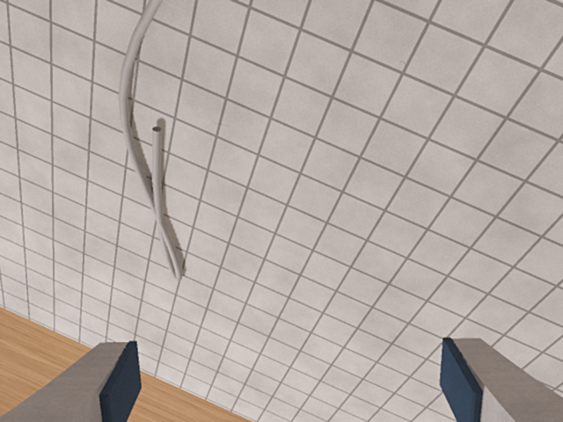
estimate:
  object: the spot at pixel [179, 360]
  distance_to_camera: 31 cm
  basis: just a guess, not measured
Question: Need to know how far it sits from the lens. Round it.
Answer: The depth is 55 cm.

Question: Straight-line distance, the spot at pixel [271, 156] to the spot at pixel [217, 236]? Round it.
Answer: That's roughly 10 cm.

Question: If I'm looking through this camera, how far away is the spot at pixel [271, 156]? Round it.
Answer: Roughly 36 cm from the viewpoint.

